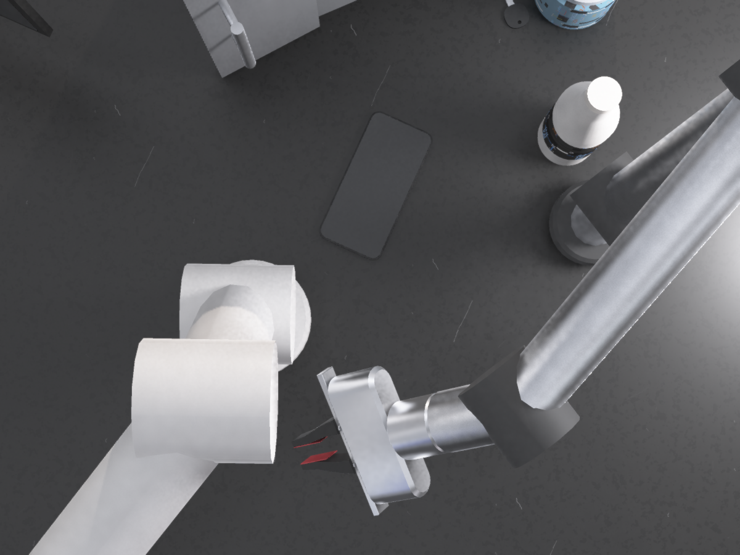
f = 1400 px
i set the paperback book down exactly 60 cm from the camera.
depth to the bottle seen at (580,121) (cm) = 127.4
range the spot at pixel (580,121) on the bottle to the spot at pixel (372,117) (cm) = 25.2
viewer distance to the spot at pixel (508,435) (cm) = 105.8
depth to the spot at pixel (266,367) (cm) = 99.3
